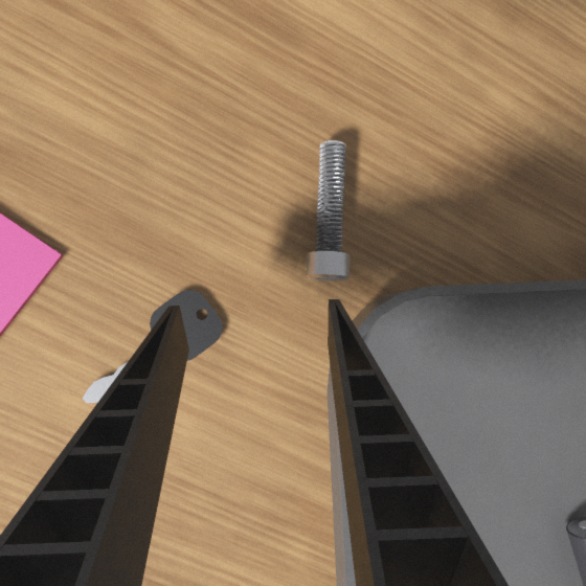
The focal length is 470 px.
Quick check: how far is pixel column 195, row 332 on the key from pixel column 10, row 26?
about 12.4 cm

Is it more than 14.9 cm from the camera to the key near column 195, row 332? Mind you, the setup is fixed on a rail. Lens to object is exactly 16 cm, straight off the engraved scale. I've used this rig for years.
yes

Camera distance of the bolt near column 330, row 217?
about 16.1 cm

